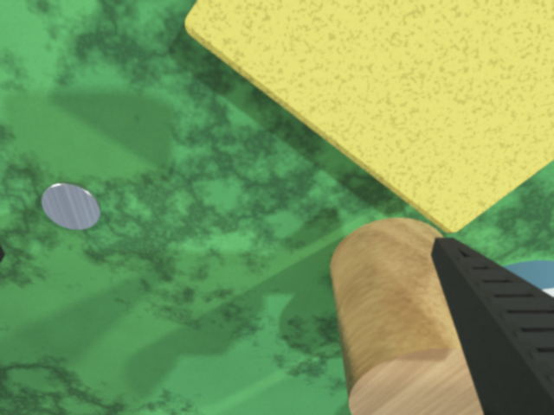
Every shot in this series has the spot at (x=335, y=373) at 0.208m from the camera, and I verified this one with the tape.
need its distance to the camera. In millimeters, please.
208
